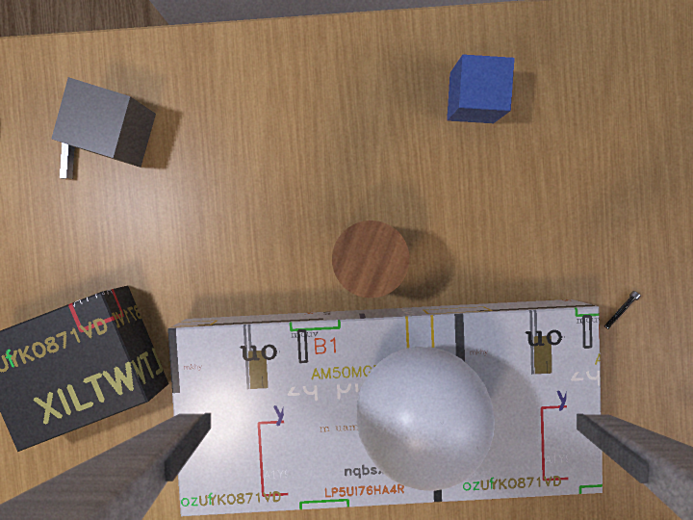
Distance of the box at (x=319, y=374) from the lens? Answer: 8.6 inches.
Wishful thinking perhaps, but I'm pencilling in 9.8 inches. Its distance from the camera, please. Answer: 8.6 inches.
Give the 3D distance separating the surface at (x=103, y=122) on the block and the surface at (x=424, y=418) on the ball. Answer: 7.5 inches.
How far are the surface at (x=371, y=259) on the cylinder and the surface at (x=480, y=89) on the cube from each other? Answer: 3.8 inches.
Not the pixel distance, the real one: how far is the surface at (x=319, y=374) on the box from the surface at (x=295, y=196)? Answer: 3.6 inches.
